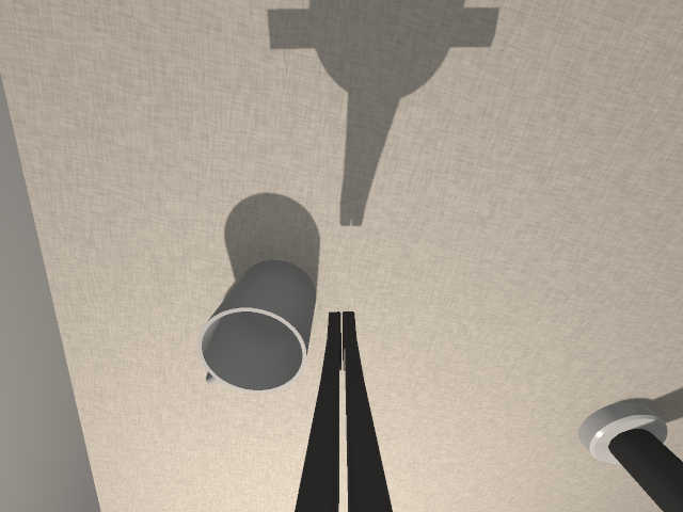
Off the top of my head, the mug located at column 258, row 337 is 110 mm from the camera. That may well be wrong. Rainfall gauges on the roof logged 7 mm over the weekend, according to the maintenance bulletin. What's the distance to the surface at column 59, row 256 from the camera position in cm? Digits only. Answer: 25
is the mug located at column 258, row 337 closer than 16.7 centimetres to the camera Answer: No.
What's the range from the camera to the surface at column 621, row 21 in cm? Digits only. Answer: 18.4
